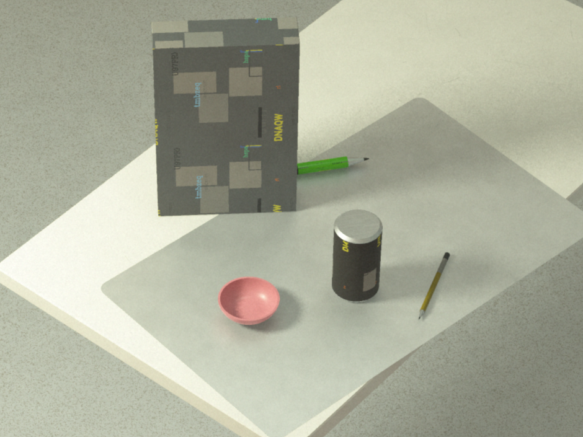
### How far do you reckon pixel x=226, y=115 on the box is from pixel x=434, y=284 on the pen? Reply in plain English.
The direct distance between pixel x=226, y=115 on the box and pixel x=434, y=284 on the pen works out to 0.37 metres.

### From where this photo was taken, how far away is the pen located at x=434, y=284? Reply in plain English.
The camera depth at the pen located at x=434, y=284 is 3.32 metres.

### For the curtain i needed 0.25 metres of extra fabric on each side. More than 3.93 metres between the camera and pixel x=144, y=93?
Yes

